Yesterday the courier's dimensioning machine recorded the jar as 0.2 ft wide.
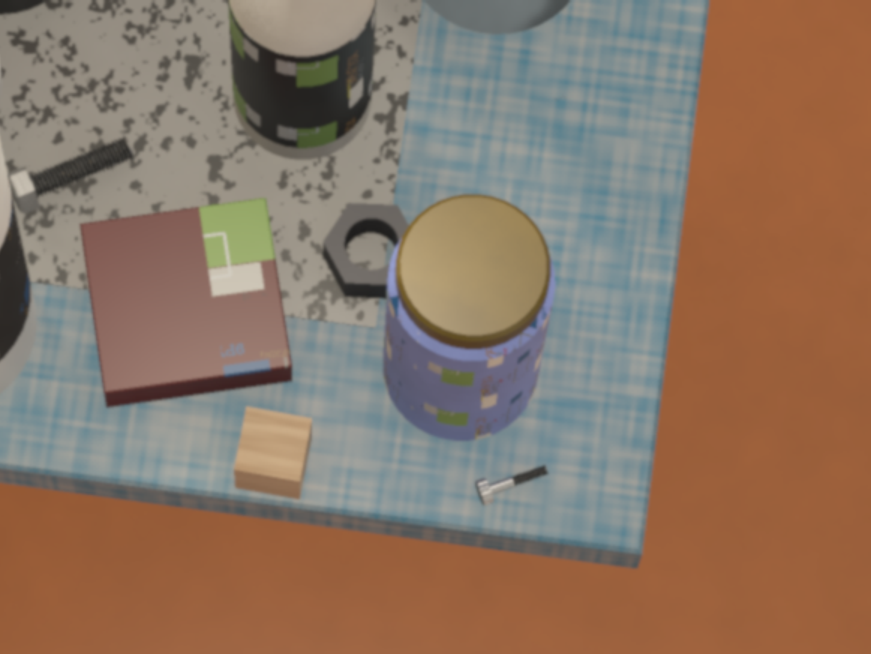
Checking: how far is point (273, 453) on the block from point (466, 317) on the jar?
I get 0.4 ft.
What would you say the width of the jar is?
0.2 ft
